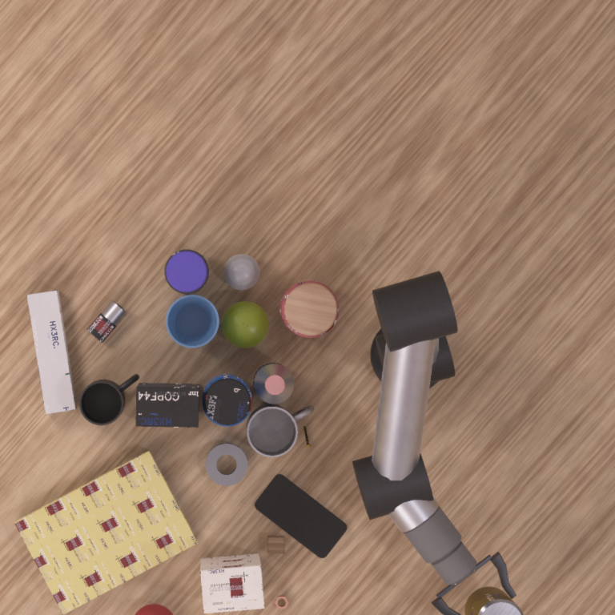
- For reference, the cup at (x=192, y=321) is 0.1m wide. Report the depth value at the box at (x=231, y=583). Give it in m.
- 4.4m
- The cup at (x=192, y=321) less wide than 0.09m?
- no
